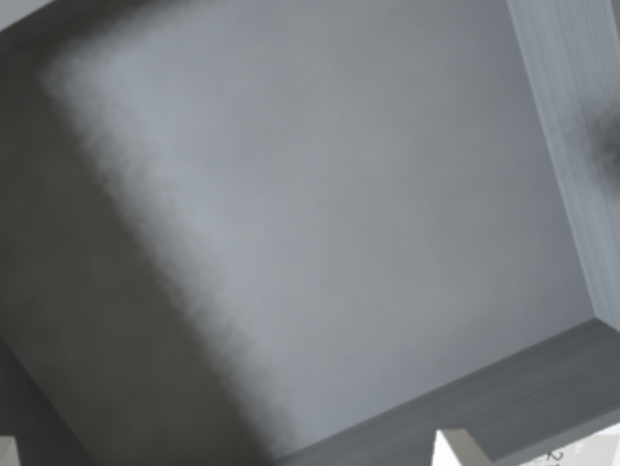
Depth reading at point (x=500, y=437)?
25.9 cm
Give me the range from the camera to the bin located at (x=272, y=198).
24.9 cm
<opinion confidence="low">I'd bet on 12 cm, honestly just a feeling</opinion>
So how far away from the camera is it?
24.9 cm
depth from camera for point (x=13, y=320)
23.8 cm
